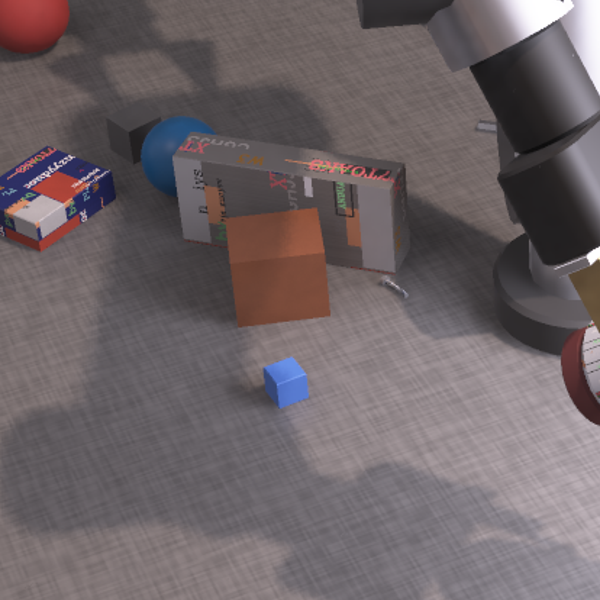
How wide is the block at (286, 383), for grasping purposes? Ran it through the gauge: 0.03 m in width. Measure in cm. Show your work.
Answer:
Physical span = 3.0 cm (as stated)
Answer: 3.0 cm
